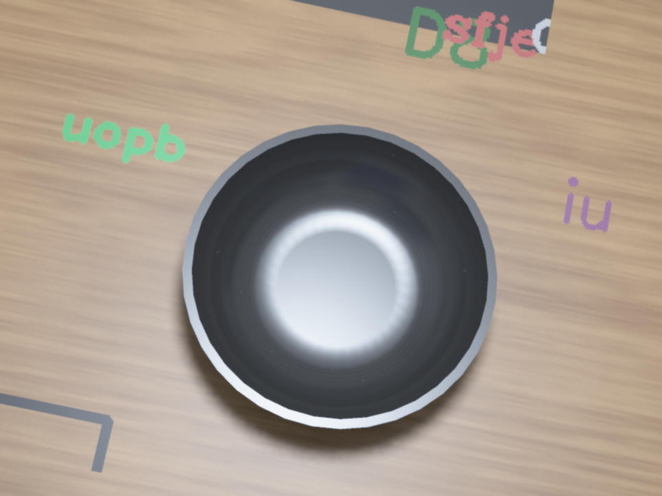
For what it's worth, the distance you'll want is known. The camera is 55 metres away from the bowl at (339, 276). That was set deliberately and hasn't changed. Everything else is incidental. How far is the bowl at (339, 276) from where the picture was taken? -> Roughly 0.64 metres. The 55 metres figure must have the wrong number or unit.
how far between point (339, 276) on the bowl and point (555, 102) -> 0.1 metres
